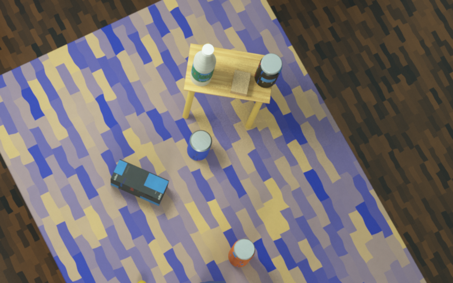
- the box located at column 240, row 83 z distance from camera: 320 cm
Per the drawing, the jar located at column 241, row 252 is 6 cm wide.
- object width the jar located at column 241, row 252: 6 cm
